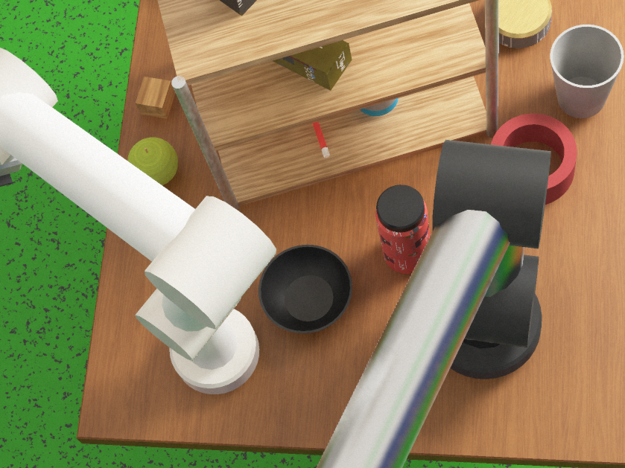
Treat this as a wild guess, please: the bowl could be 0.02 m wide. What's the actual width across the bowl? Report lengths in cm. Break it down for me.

Distance ≈ 166.3 cm
Opposite edges: (258, 289), (351, 289)
Span in the image = 351 - 258 = 93 px
Focal length ≈ 1350 px
Real span = distance · span in the image / focal length = 166.3 · 93 / 1350 = 11.5 cm
